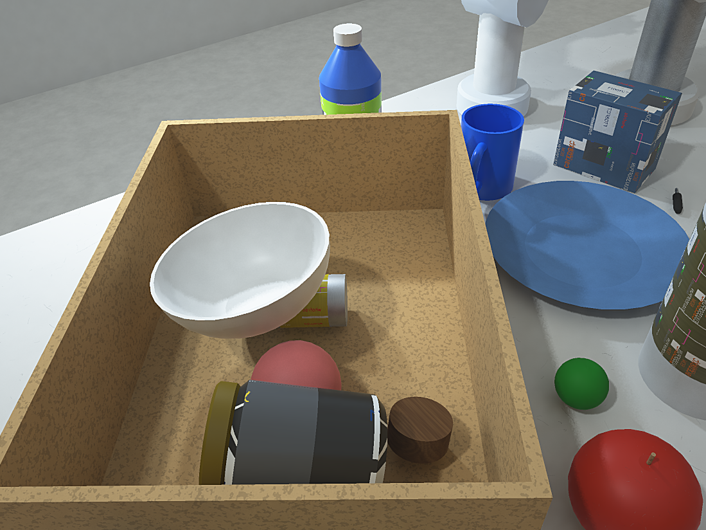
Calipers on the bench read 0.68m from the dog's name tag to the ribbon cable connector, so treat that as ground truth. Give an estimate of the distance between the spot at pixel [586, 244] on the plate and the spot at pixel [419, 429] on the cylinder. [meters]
0.304

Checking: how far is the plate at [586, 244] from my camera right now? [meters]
0.603

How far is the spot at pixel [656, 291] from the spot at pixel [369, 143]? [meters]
0.307

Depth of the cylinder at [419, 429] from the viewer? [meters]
0.412

